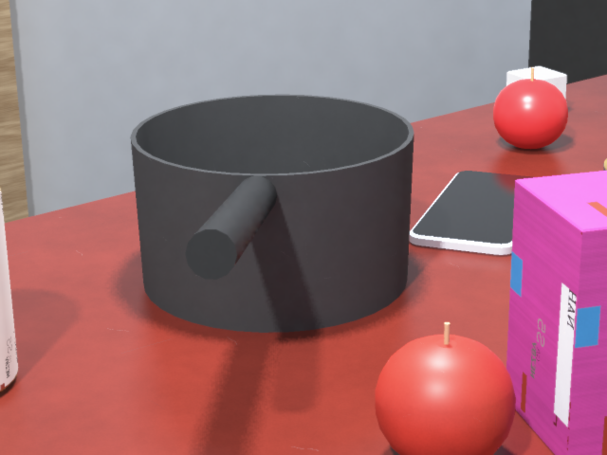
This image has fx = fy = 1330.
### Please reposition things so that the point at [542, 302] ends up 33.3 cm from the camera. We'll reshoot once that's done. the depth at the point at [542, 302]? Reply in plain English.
The depth is 62.4 cm.

